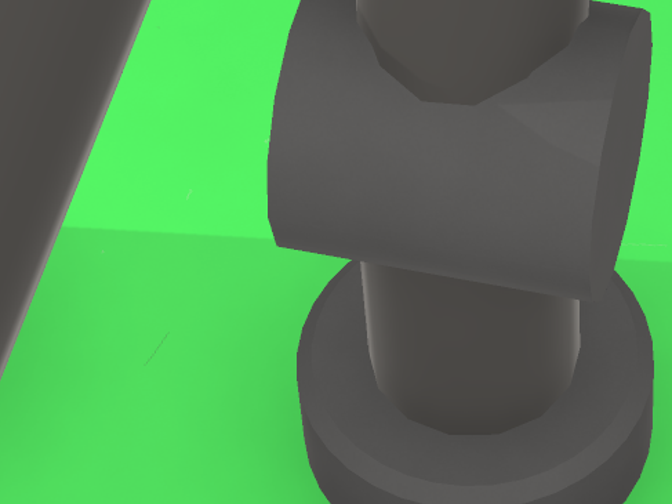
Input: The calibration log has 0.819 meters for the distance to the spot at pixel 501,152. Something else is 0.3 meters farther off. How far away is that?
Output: 1.119 meters
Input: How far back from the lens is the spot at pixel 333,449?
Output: about 0.923 meters
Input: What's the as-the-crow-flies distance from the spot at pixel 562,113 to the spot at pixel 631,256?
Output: about 0.193 meters
